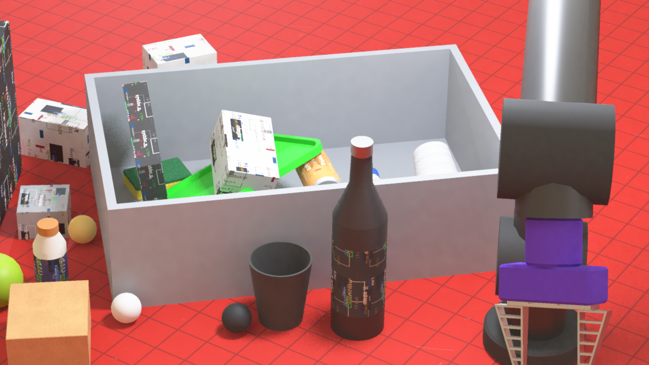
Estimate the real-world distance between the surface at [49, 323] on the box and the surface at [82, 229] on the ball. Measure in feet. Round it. About 1 foot.
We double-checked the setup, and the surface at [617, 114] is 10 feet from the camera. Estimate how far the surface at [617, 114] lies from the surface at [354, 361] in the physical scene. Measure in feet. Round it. About 3 feet.
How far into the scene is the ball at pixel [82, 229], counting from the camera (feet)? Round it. About 9 feet.
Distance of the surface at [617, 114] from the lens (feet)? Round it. 10 feet.
